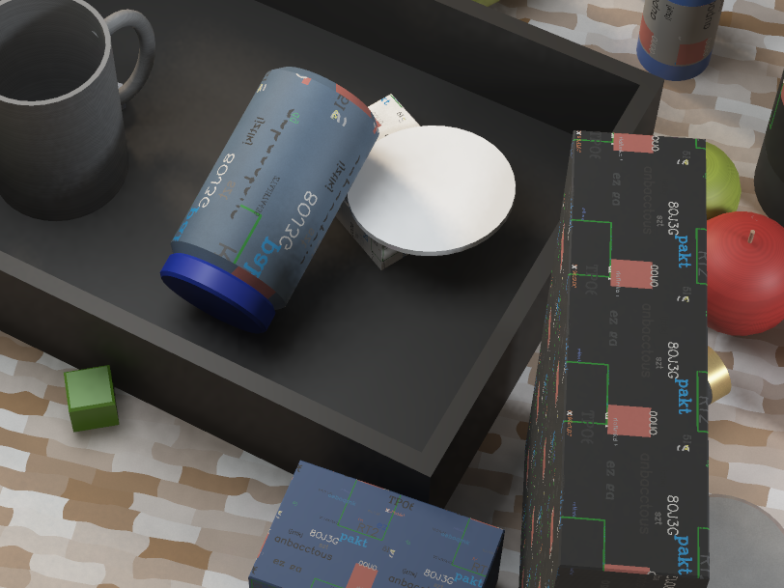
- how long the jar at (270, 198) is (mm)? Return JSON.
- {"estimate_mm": 150}
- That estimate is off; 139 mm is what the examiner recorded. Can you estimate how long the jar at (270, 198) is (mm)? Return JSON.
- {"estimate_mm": 139}
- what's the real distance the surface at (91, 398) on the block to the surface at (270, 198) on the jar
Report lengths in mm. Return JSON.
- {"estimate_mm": 140}
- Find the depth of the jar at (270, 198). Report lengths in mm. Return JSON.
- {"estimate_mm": 1067}
